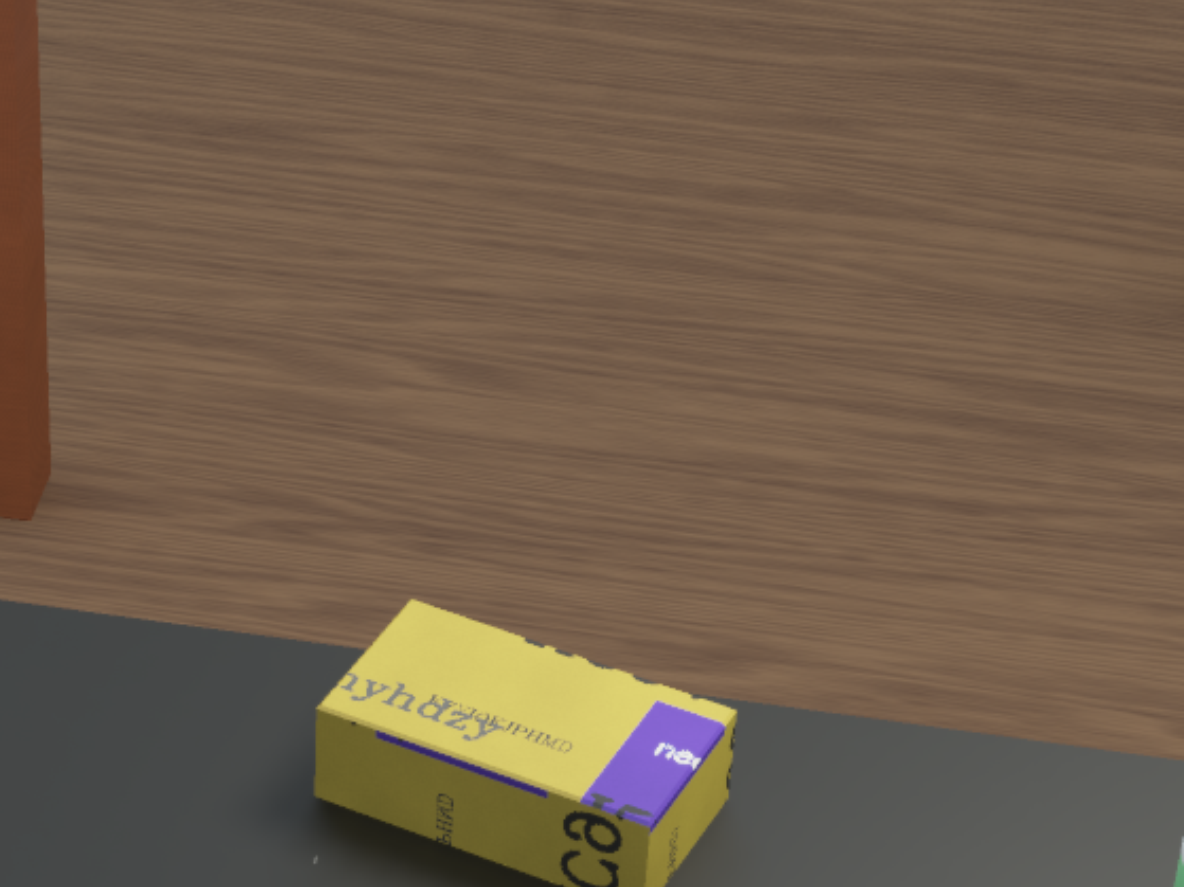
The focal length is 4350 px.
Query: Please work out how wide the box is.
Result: 52 millimetres wide.
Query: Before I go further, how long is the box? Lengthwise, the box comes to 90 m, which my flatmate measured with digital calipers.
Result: Roughly 90 millimetres. The 90 m figure must have the wrong number or unit.
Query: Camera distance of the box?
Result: 963 millimetres.
